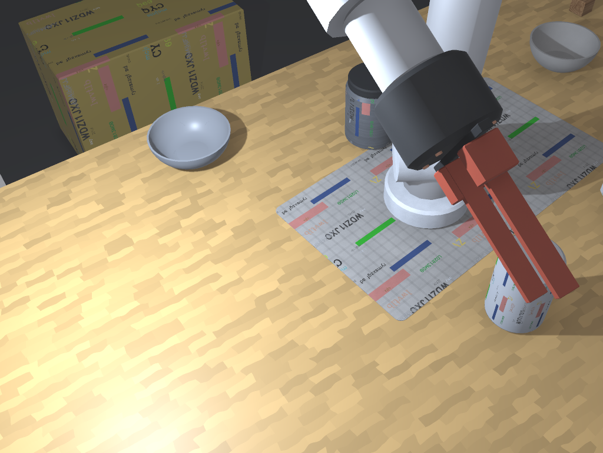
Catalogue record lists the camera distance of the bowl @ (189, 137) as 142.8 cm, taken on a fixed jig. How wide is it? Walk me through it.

Distance from the camera = 142.8 cm (from the question)
Edge pixels: (146, 137), (229, 137)
Apparent size = 229 − 146 = 83 px
Focal length ≈ 670 px
Real size = distance from the camera × apparent size / focal length = 142.8 × 83 / 670 = 17.7 cm
